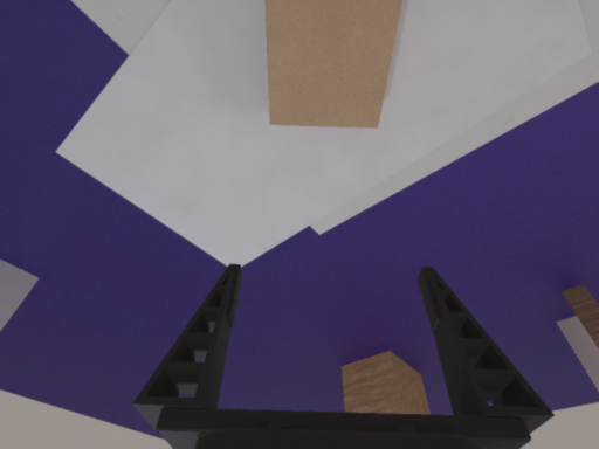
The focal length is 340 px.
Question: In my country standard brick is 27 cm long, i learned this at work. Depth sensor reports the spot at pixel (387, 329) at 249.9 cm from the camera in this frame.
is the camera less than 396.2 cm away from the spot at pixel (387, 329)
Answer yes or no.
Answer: Yes.

